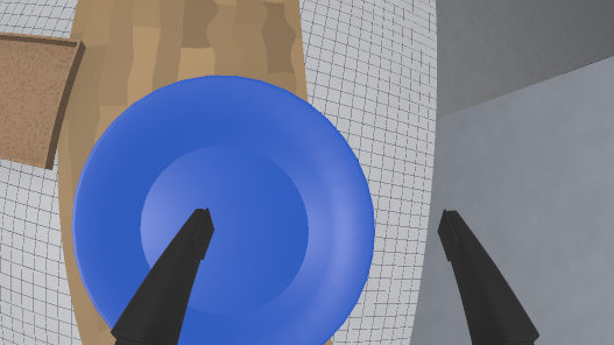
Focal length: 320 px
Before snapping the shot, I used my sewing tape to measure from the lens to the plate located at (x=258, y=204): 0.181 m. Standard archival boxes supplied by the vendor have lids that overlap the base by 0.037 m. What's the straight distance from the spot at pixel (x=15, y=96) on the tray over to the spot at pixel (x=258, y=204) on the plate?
approx. 0.171 m
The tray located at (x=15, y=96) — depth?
approx. 0.139 m
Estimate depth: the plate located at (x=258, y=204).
0.181 m
